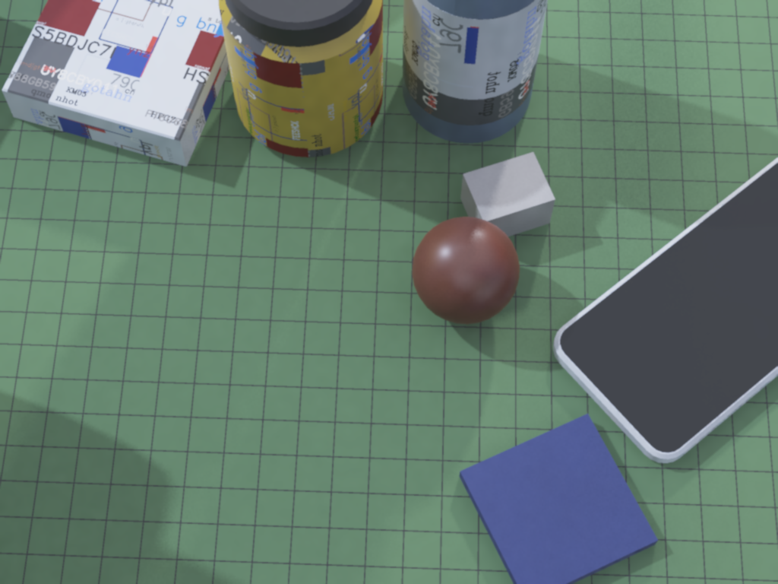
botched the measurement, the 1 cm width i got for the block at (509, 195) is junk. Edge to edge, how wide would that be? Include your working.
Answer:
Depth ≈ 59.6 cm
Edges: (466, 211), (548, 185)
Apparent size = √((548 - 466)² + (211 - 185)²) = 86 px
Focal length ≈ 1440 px
True size = depth · apparent size / focal length = 59.6 · 86 / 1440 = 3.6 cm
